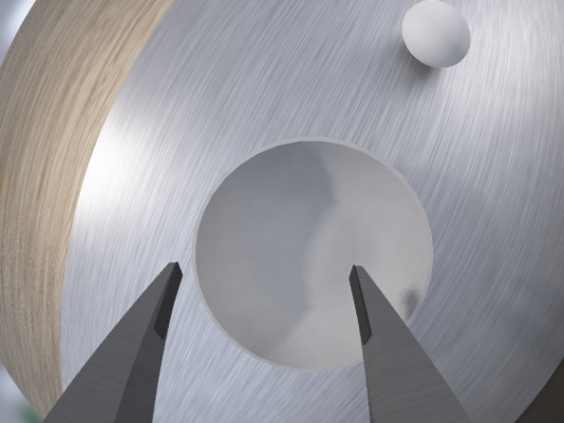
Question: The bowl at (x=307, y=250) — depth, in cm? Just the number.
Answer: 19

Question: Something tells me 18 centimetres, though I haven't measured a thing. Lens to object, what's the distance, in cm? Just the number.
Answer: 19

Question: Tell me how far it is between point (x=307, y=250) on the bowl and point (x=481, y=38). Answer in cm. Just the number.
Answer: 27

